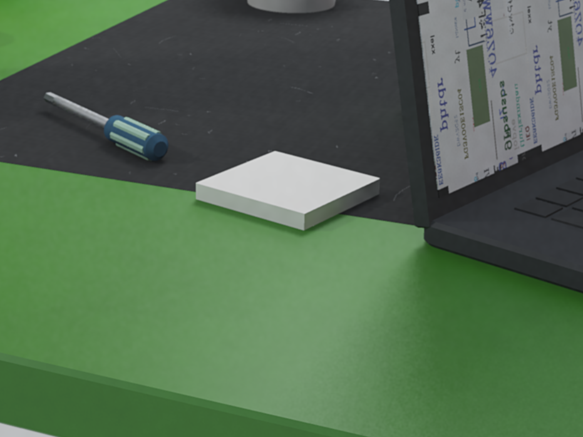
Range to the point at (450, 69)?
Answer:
The distance from the camera to the point at (450, 69) is 66 centimetres.
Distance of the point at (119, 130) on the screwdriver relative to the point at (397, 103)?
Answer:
A string stretched from the point at (119, 130) on the screwdriver to the point at (397, 103) would measure 18 centimetres.
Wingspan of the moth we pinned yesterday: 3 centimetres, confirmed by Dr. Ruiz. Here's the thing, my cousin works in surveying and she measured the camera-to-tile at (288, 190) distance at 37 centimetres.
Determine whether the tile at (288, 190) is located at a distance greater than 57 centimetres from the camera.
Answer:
Nope.
